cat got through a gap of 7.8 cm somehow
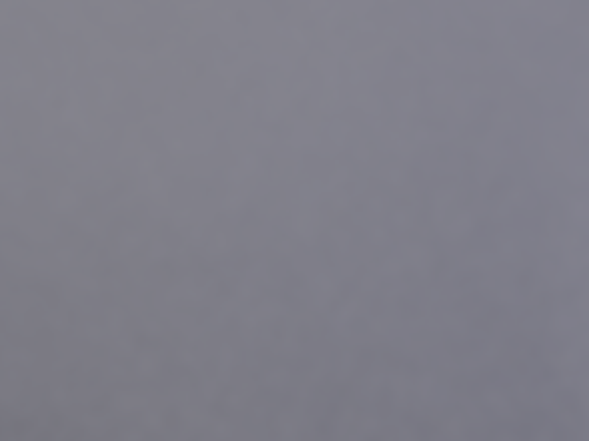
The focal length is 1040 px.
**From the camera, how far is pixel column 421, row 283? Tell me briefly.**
The depth is 13 cm.

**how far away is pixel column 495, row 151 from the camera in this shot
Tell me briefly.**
It's roughly 13.1 cm from the lens.

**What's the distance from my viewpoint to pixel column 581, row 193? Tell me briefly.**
13.2 cm from the camera.

